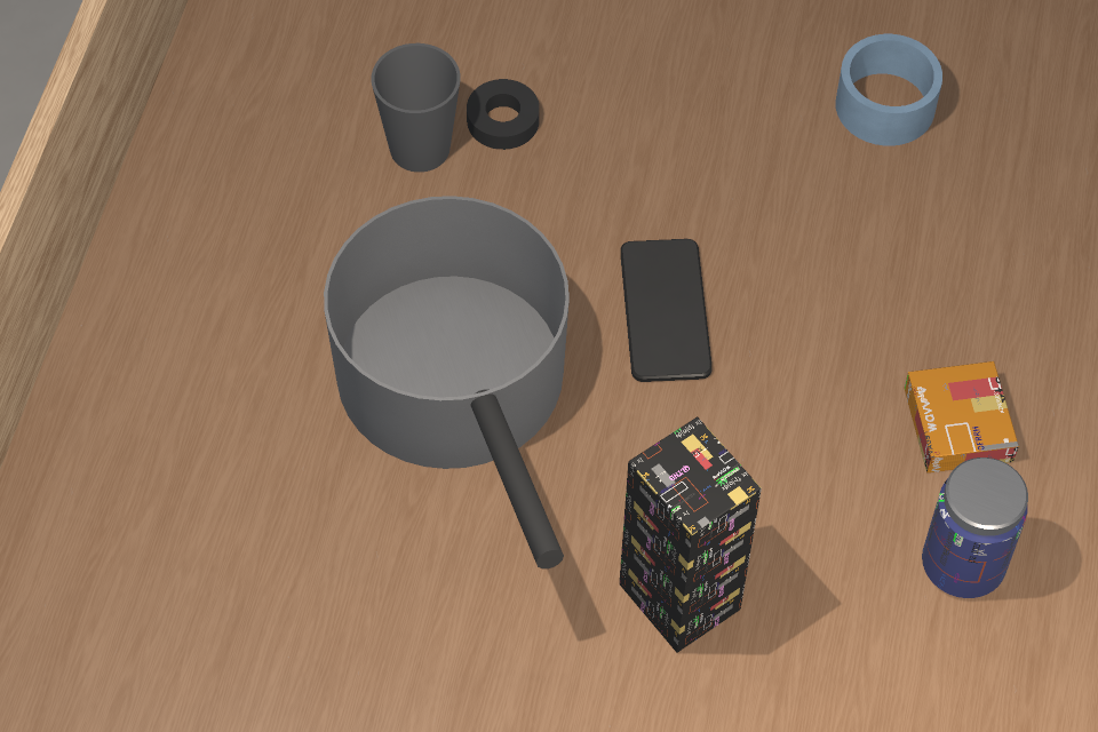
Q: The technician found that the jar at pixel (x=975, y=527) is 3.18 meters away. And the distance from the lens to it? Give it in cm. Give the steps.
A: Depth = 318.0 cm (given)
Answer: 318.0 cm
